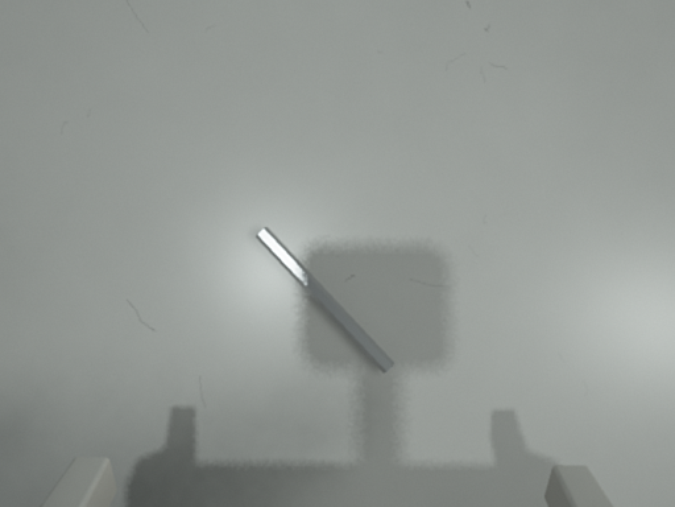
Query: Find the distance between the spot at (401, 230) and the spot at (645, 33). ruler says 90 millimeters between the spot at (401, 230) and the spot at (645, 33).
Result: 90 millimeters.
